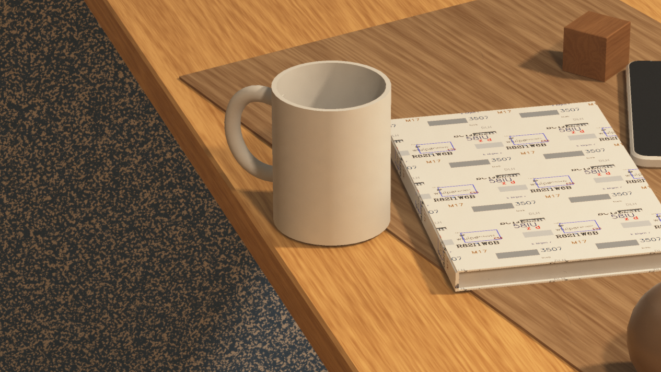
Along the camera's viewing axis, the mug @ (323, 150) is 1.7 meters out.
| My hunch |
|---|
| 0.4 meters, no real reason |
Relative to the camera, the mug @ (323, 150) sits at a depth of 1.7 meters.
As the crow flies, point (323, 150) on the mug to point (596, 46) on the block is 0.3 meters.
